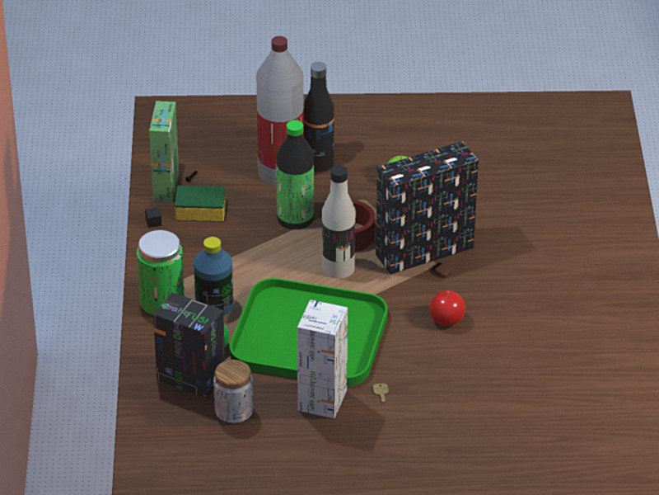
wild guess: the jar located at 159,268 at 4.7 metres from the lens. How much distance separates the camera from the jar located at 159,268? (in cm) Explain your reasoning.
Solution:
Actual size: about 7.8 cm
Edges: (138, 273), (182, 270)
Size in the image = sqrt((182 - 138)^2 + (273 - 270)^2) = 44 px
Focal length: about 2490 px
Depth = focal length * actual size / size in the image = 2490 * 7.8 / 44 = 441.4 cm
